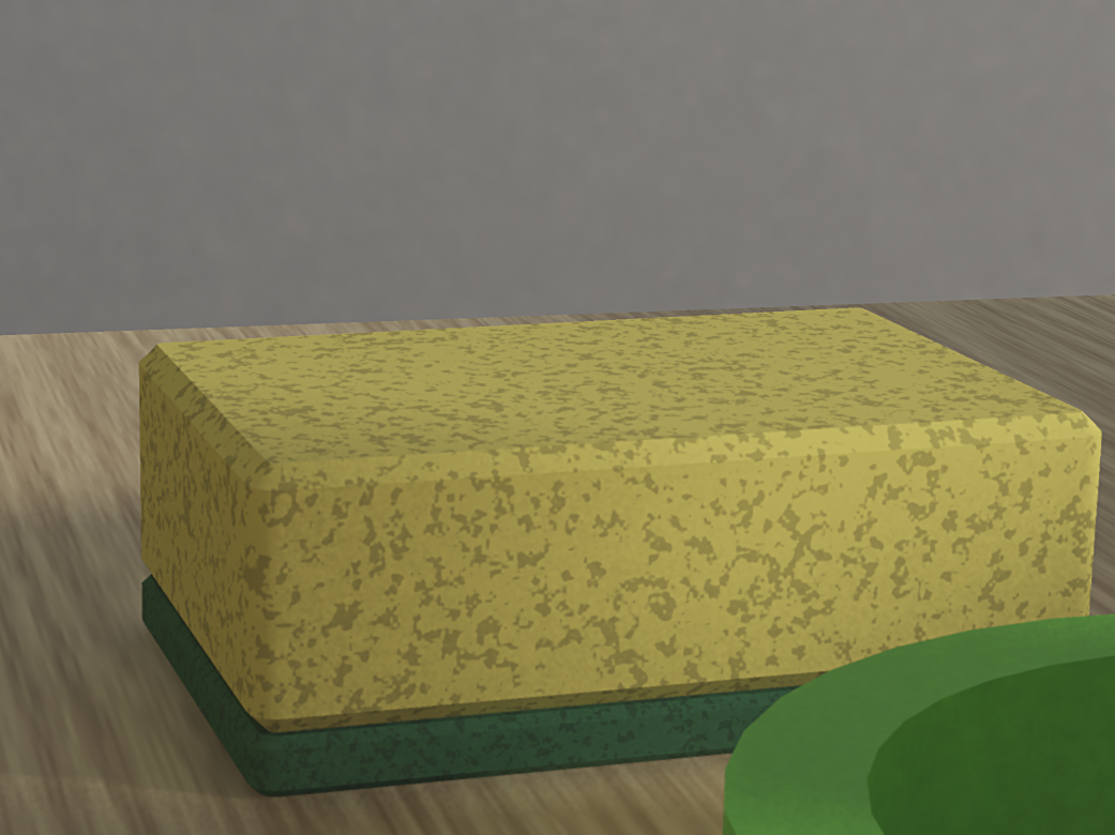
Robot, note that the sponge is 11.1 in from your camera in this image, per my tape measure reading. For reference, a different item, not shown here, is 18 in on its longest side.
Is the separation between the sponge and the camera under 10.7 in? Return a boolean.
false

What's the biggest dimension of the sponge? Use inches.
4 in

